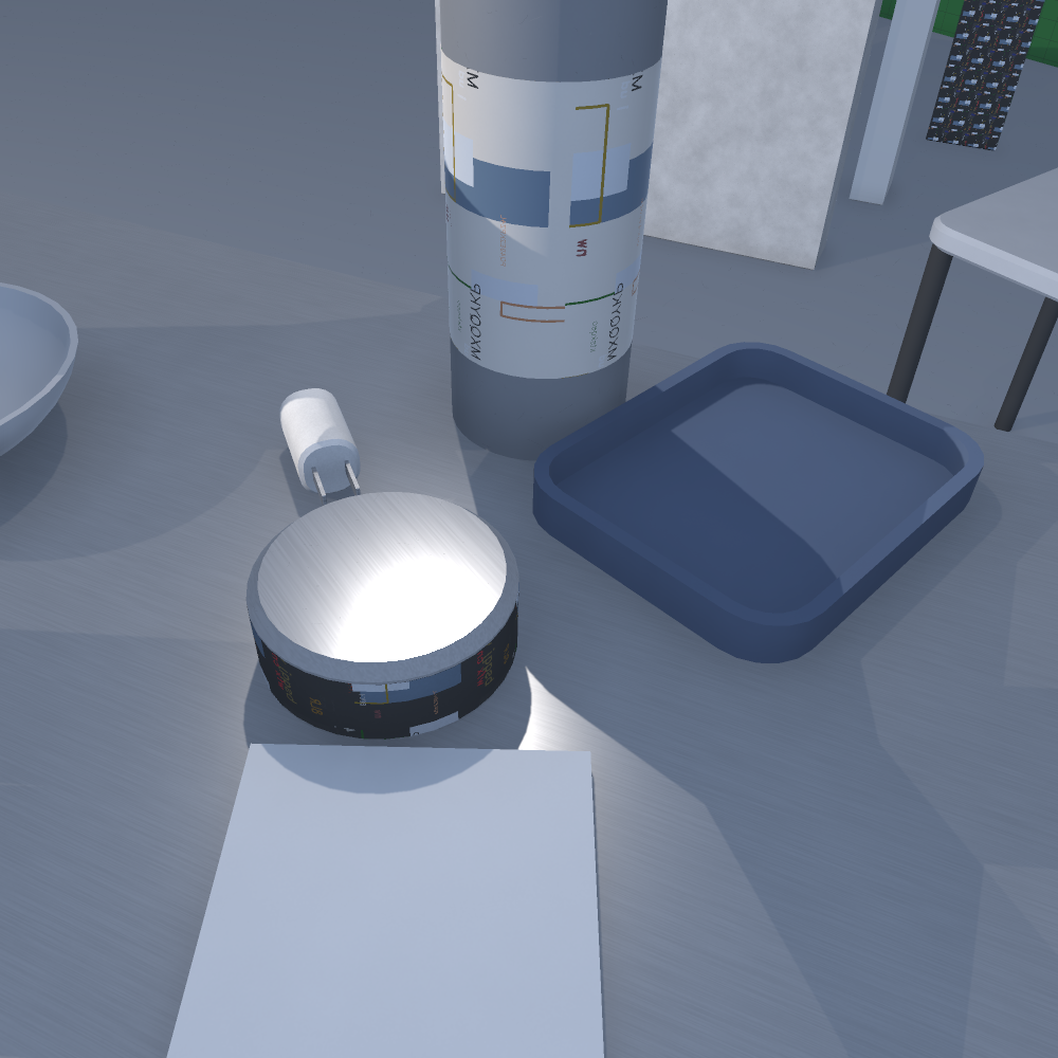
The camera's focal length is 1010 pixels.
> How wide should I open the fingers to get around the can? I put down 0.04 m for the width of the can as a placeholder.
Just about 0.08 m.
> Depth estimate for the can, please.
0.3 m or so.
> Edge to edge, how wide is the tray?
About 0.13 m across.
